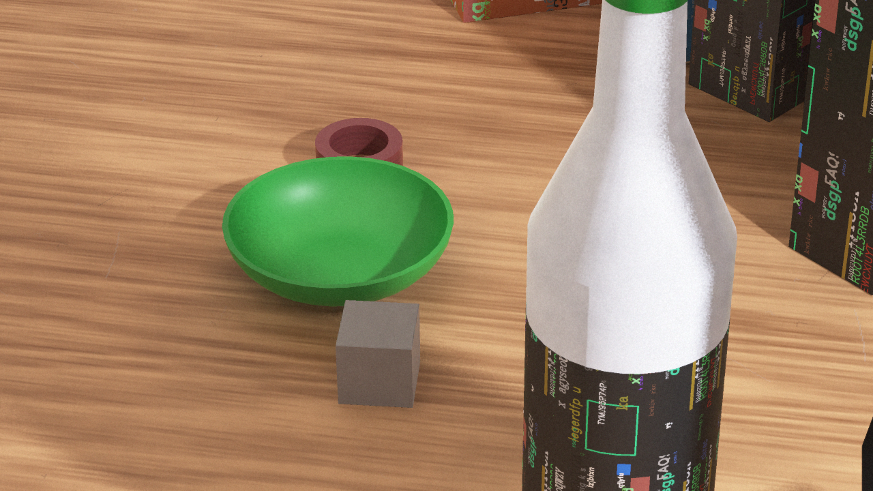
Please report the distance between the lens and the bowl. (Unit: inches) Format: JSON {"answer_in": 42.5}
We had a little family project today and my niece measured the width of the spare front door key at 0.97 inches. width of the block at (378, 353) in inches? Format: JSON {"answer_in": 1.6}
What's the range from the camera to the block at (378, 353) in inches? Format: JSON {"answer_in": 37.4}
